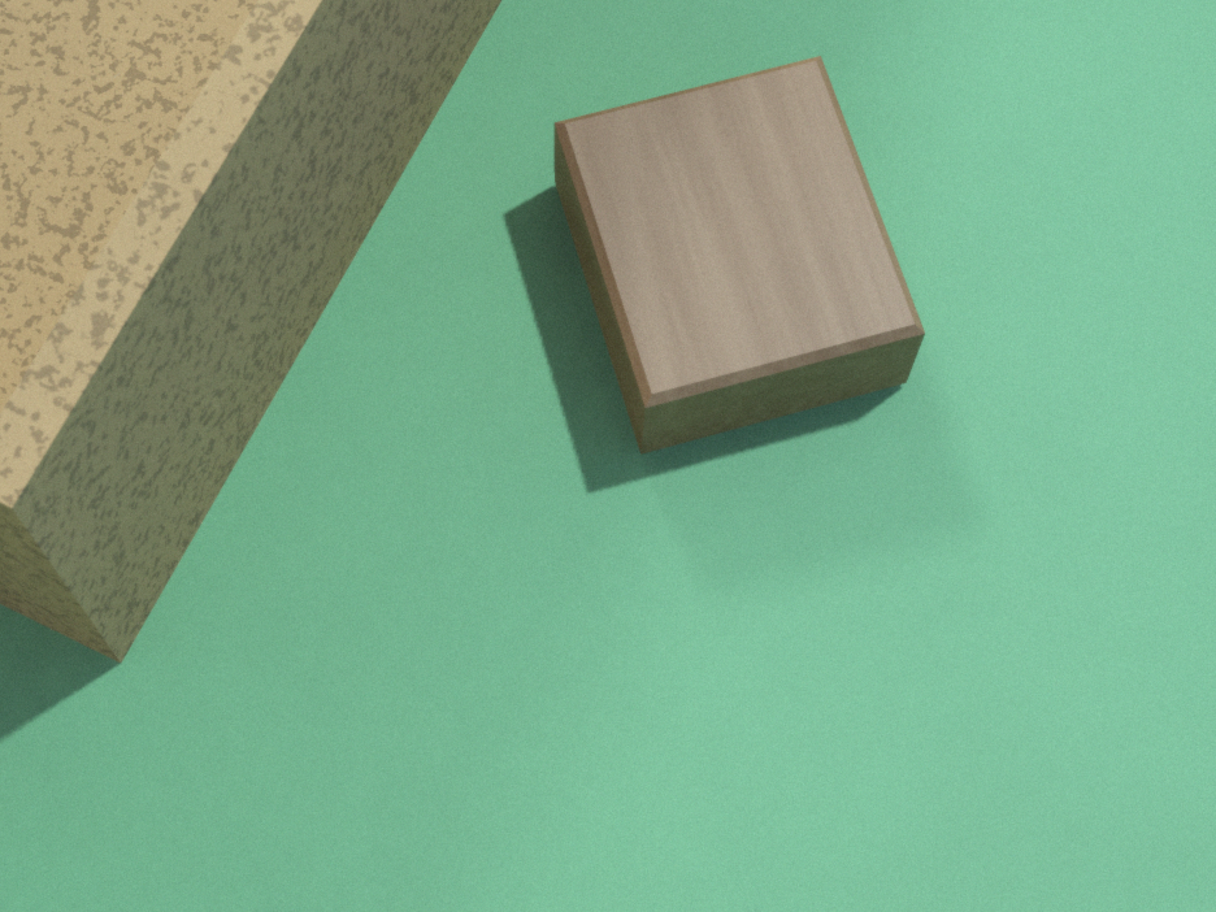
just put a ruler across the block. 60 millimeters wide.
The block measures 60 millimeters across.
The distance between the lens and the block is 448 millimeters.
